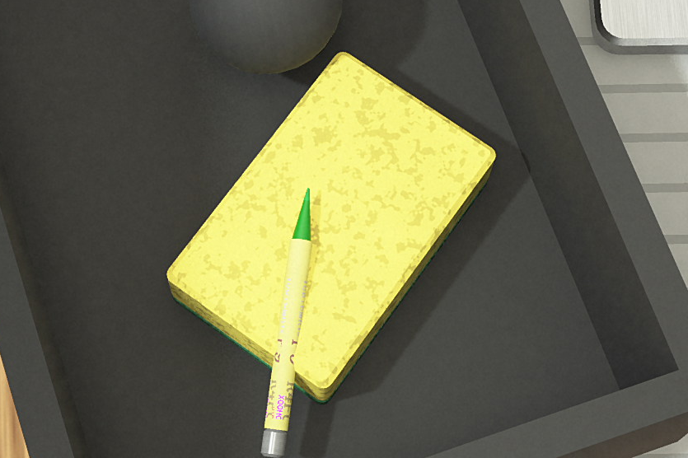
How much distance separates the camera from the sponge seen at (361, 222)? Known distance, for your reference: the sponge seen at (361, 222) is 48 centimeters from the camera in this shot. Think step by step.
Depth ≈ 48.0 cm (your figure)
There's nothing to calculate: the depth is 48.0 cm.
